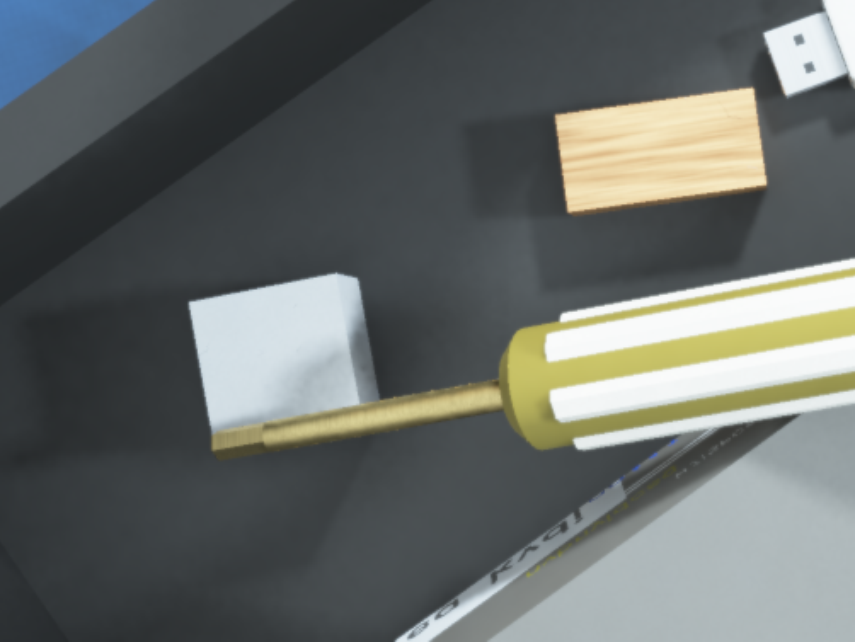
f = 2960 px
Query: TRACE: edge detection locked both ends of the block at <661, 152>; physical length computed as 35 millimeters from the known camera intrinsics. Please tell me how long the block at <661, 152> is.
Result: 35 millimeters
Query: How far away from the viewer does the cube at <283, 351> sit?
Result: Roughly 510 millimeters
